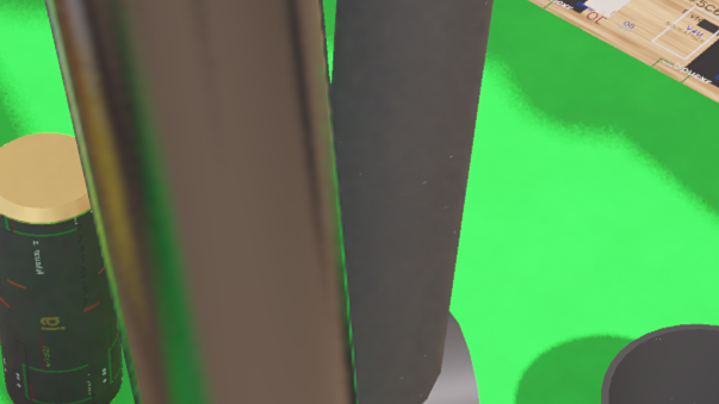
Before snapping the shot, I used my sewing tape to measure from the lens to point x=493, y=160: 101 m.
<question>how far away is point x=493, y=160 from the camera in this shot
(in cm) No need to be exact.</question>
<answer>I think there's been a mix-up: it looks like 101 cm, not 101 m.</answer>
